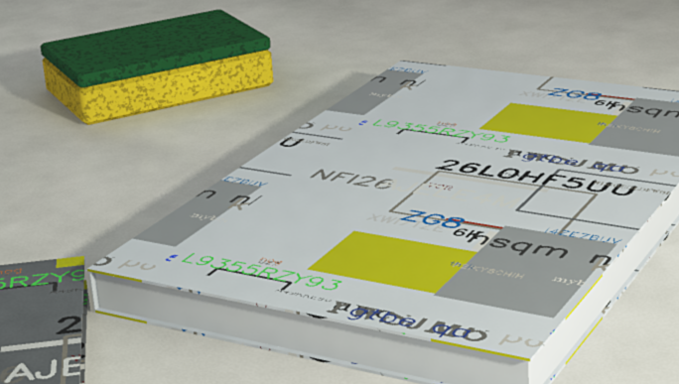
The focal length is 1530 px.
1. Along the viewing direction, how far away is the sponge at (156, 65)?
689 mm.
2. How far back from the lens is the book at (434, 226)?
522 mm.
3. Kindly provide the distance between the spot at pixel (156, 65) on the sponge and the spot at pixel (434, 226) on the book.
214 mm.
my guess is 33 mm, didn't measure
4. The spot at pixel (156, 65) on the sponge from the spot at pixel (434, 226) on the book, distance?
214 mm.
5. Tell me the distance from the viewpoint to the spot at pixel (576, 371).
458 mm.
